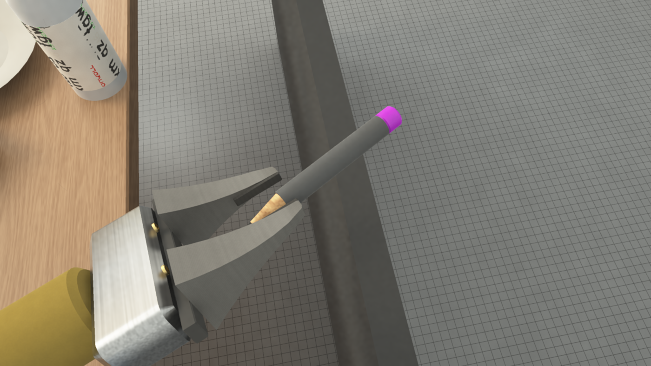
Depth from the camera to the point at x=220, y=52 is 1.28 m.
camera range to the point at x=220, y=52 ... 1.28 m
